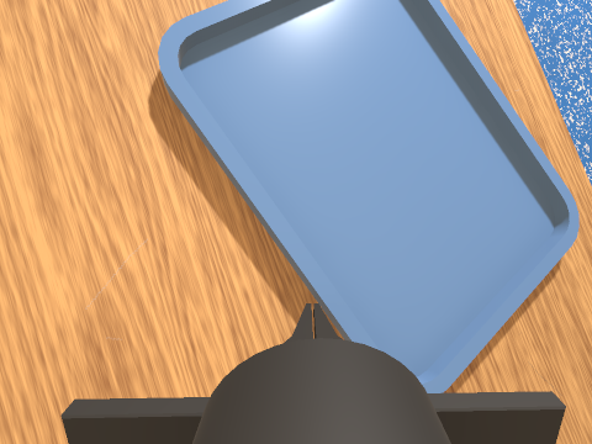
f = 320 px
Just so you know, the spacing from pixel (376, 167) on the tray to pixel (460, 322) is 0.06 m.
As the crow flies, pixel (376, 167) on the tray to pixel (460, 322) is 0.06 m.
